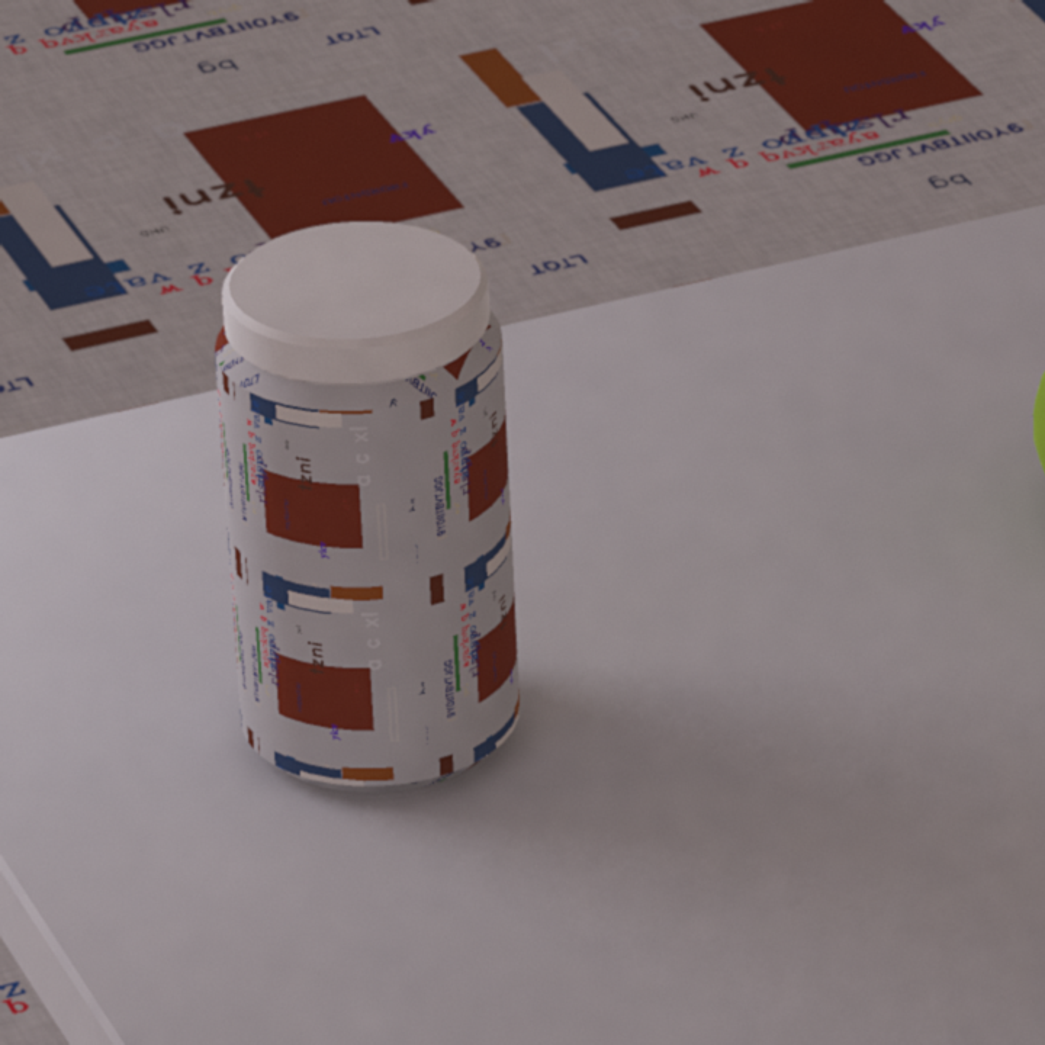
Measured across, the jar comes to 0.08 meters.
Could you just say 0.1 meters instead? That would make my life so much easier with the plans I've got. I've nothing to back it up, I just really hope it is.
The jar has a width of 0.08 meters.
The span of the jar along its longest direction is 0.16 meters.
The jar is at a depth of 2.02 meters.
